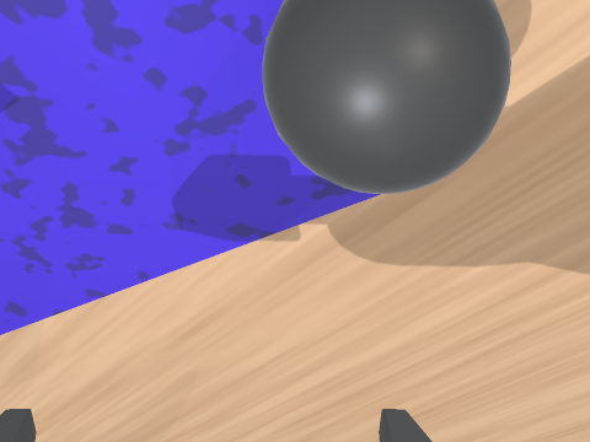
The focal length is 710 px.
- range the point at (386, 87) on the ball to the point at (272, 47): 2cm
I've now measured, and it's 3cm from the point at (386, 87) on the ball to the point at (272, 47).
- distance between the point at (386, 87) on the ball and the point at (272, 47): 3cm
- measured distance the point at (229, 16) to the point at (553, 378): 25cm
